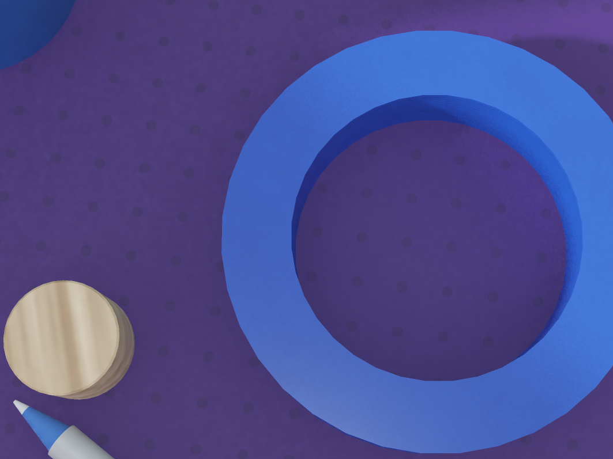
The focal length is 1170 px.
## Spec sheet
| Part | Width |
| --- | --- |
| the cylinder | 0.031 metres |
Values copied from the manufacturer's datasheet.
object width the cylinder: 0.031 metres
